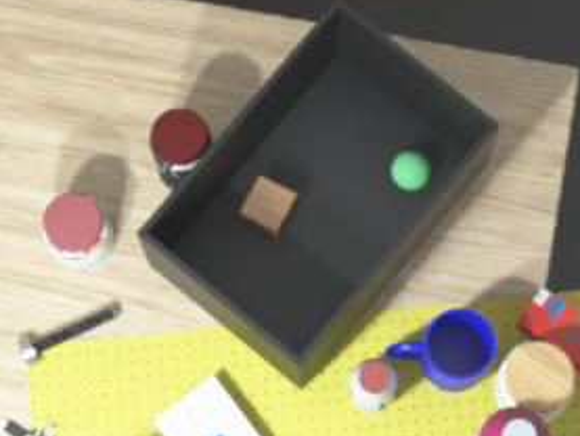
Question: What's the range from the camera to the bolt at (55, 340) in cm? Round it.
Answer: about 224 centimetres

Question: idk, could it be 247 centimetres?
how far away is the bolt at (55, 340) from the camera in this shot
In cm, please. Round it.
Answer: about 224 centimetres

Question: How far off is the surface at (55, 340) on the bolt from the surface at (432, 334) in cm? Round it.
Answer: about 38 centimetres

